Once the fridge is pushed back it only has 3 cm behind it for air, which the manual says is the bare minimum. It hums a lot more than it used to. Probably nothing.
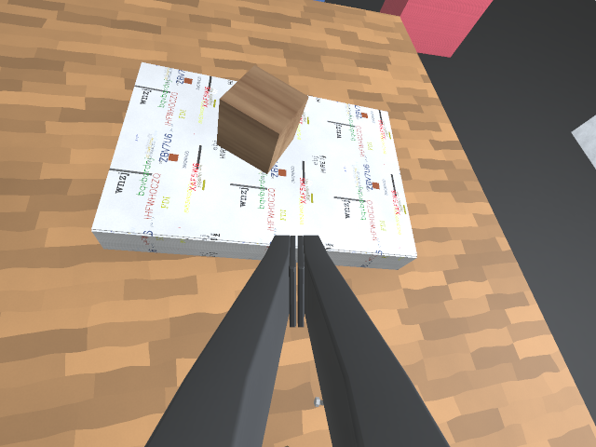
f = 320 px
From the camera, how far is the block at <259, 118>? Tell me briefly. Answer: About 20.4 cm.
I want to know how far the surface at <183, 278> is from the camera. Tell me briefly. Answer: Around 21.9 cm.
